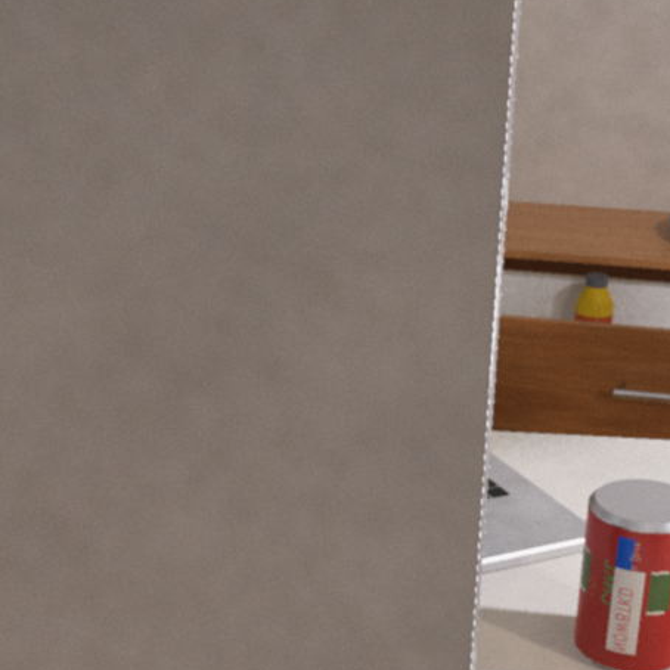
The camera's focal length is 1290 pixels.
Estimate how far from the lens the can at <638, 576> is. 781 millimeters.
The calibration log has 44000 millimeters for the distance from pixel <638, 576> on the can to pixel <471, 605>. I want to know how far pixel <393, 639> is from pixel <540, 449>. 812 millimeters.
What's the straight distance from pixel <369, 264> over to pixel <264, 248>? 27 millimeters.
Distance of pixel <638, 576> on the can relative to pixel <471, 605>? Roughly 454 millimeters. The 44000 millimeters figure must have the wrong number or unit.
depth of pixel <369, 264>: 332 millimeters.
